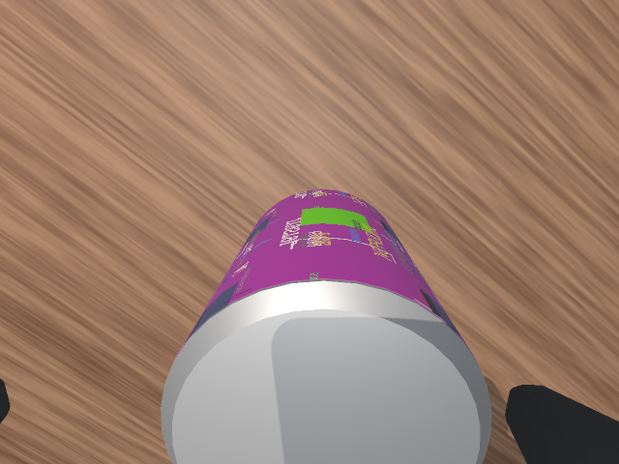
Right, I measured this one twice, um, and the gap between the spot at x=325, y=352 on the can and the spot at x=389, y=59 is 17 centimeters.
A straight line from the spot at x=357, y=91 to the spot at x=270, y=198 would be 7.9 centimeters long.
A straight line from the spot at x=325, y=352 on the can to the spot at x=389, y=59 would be 17 centimeters long.
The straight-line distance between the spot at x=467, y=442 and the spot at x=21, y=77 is 27.3 centimeters.
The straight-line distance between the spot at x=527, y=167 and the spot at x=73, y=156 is 26.5 centimeters.
